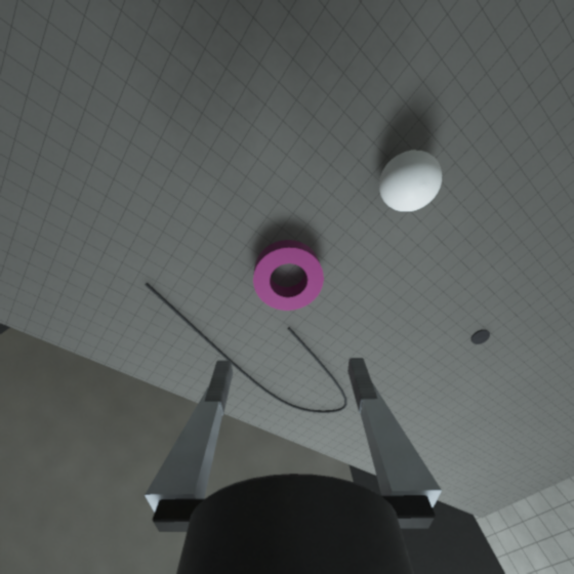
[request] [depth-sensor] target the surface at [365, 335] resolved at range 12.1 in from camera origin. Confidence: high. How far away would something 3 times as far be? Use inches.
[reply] It works out to 36.3 in.
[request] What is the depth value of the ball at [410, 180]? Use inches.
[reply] That's 7.3 in.
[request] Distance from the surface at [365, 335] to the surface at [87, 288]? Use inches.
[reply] 11.7 in
